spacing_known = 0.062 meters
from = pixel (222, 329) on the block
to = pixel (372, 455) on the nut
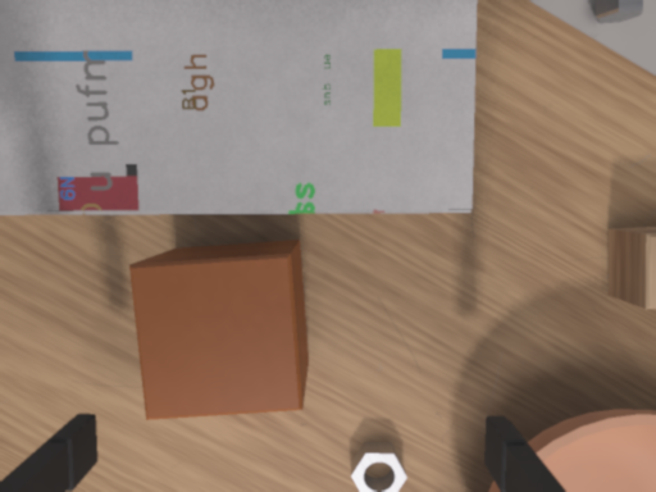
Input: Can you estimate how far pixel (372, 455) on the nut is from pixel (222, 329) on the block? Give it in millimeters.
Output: 62 mm
